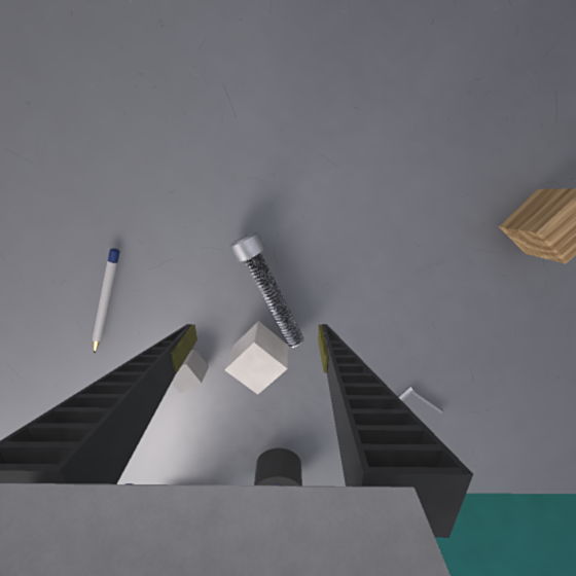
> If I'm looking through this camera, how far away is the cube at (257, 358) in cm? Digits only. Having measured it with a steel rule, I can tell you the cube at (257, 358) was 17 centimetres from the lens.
17
